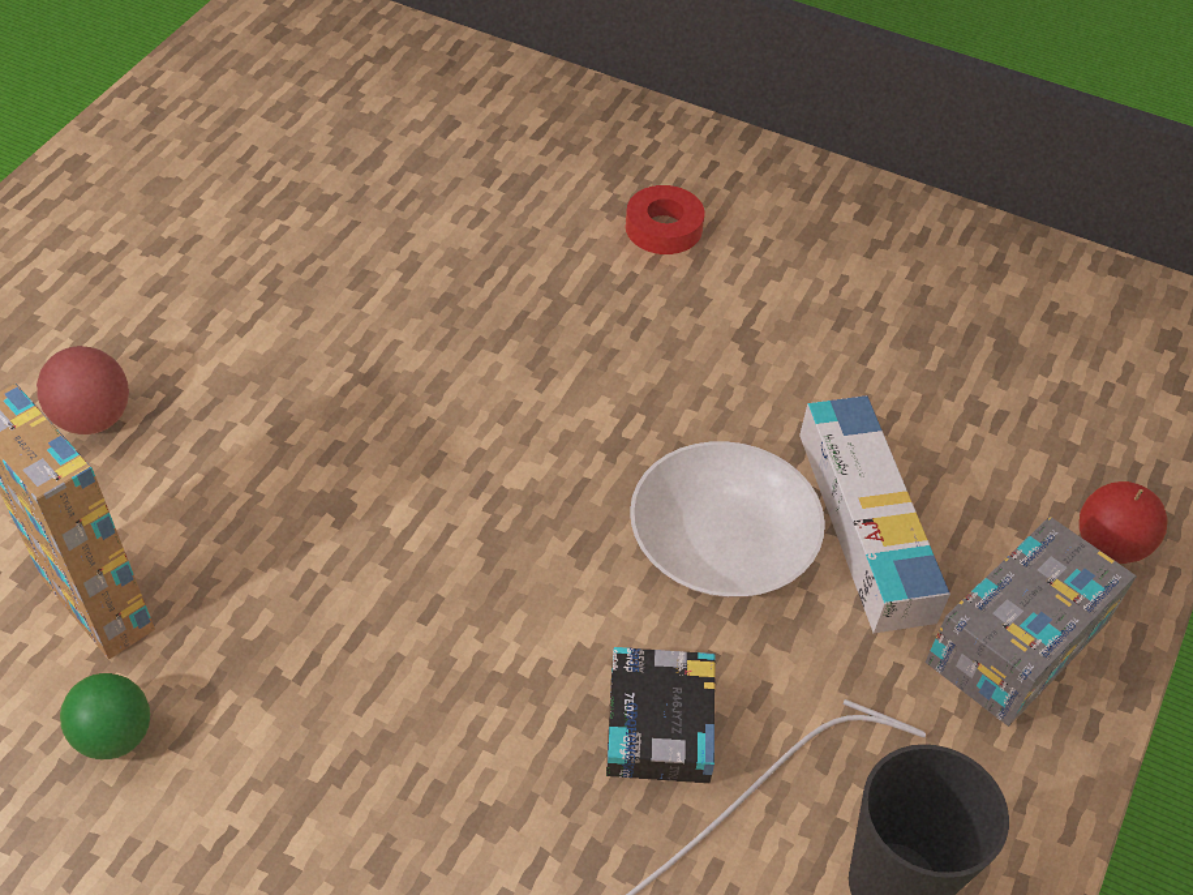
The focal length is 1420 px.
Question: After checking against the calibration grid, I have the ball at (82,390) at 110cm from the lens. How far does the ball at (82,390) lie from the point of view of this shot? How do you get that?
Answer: Distance from the camera ≈ 110.0 cm (given)
So the depth is 110.0 cm.
